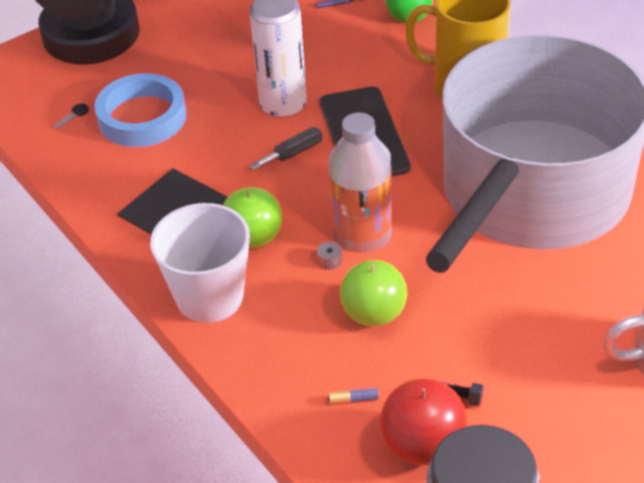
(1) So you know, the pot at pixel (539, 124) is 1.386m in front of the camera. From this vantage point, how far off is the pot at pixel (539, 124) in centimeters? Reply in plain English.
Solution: That's given as 138.6 centimetres.
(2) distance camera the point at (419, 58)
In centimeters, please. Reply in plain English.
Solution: The camera is 143.6 centimetres from the point at (419, 58).
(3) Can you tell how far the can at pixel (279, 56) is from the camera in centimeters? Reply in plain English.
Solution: Depth: 135.6 centimetres.
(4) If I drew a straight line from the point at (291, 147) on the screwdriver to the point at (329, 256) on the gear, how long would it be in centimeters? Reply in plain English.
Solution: I get 16.5 centimetres.
